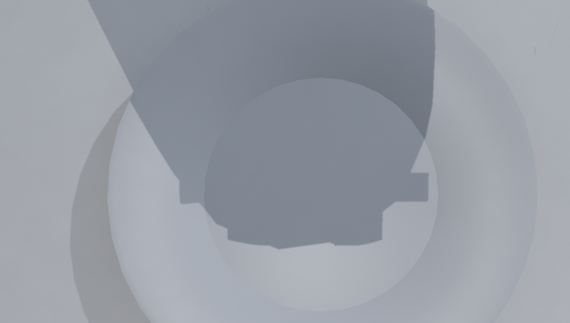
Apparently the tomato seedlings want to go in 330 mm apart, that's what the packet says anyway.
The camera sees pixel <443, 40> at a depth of 251 mm.
